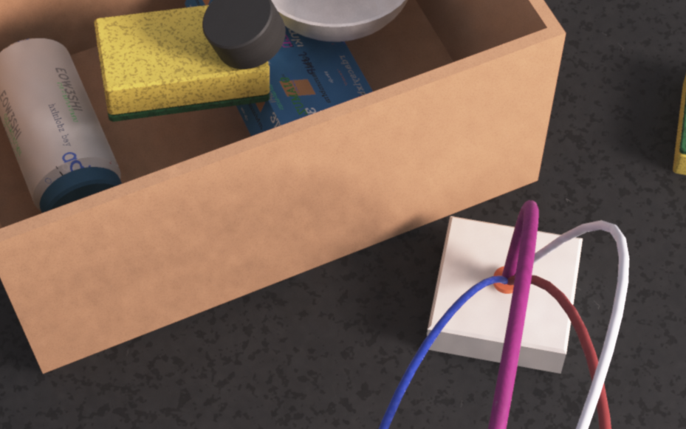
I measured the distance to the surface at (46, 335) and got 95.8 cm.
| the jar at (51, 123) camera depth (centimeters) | 102.5 |
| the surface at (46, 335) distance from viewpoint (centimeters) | 95.8 |
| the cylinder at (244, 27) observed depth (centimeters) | 96.8 |
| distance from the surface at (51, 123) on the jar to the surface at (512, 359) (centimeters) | 45.4 |
